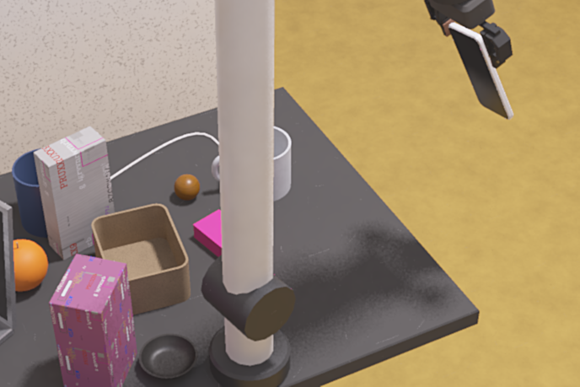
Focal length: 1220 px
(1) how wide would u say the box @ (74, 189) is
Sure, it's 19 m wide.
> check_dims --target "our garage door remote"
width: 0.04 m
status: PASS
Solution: About 0.1 m, going by the photo. Is 19 m a typo?
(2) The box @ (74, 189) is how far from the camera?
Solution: 1.72 m
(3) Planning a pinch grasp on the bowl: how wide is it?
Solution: 0.08 m
